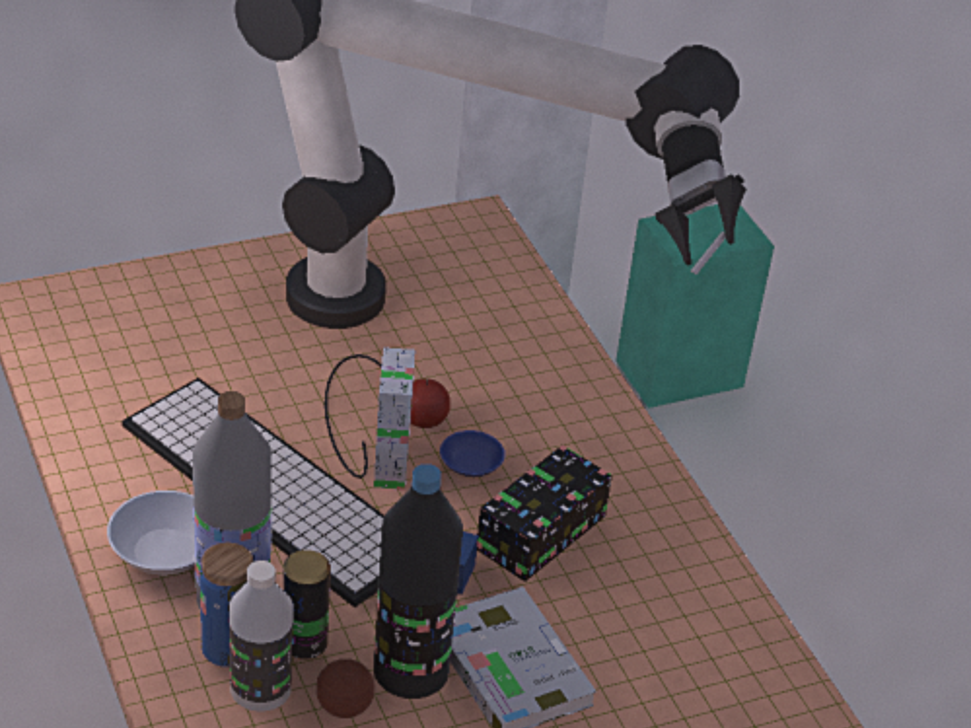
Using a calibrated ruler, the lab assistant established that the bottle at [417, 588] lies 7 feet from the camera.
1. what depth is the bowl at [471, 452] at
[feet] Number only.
8
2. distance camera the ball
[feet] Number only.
7
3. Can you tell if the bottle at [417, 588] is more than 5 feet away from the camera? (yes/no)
Yes
